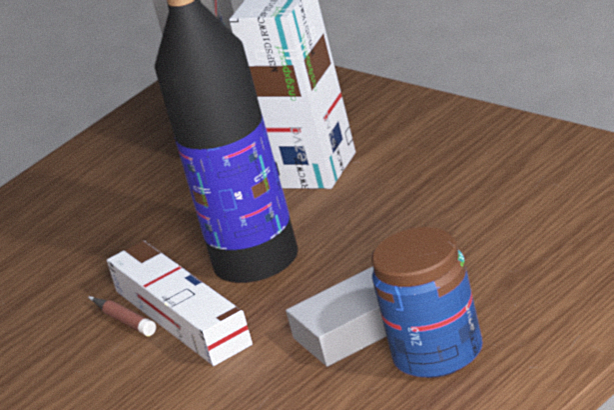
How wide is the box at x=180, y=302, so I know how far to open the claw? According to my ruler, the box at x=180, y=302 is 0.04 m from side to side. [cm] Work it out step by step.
True size = 4.0 cm (as stated)
So the width is 4.0 cm.
